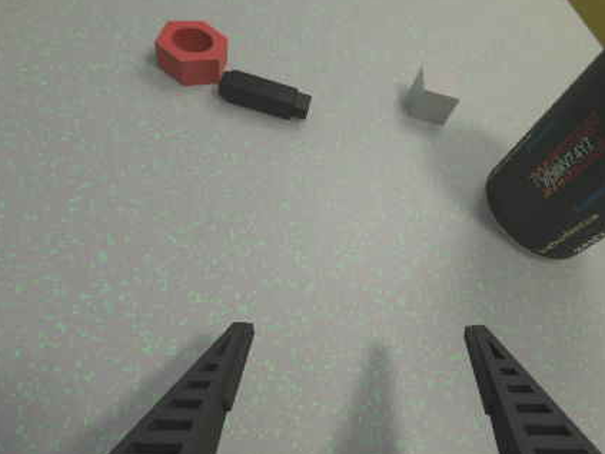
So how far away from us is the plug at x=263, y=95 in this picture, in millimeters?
Approx. 210 mm.
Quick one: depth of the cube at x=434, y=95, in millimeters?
Approx. 225 mm.
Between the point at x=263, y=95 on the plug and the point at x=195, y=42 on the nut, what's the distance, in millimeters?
Approx. 56 mm.
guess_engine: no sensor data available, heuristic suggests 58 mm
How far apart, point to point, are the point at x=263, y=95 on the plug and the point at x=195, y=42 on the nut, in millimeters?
Approx. 56 mm.
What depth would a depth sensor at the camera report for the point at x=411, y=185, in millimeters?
Approx. 216 mm.
